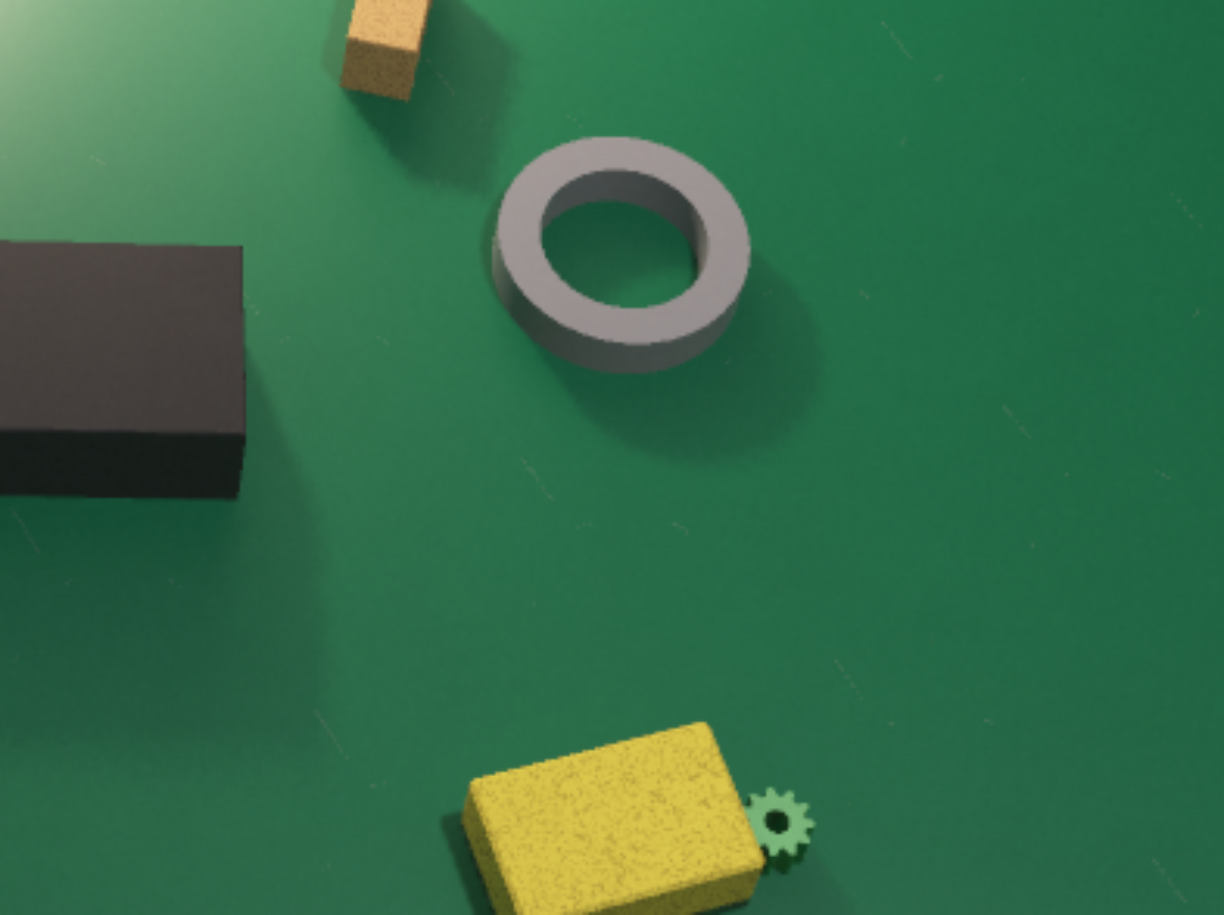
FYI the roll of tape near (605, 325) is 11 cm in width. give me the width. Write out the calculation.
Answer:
Physical span = 11.0 cm (your figure)
No estimate is needed, so the answer is 11.0 cm.
